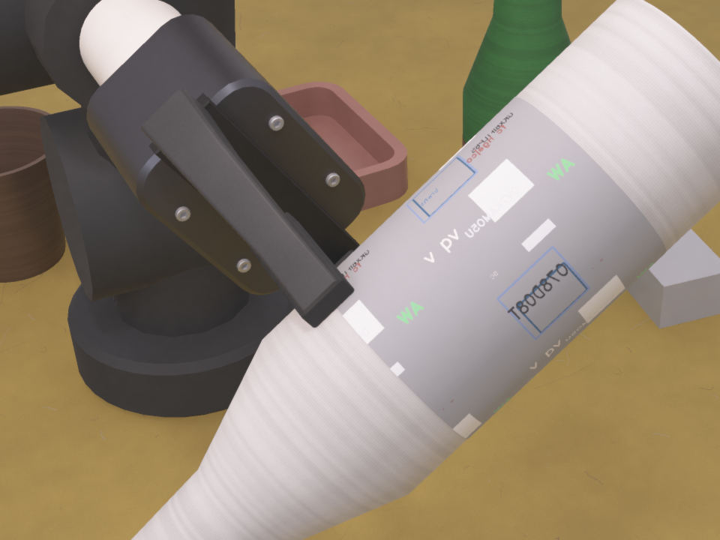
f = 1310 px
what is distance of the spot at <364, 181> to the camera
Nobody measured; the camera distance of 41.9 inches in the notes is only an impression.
The spot at <364, 181> sits about 31.4 inches away.
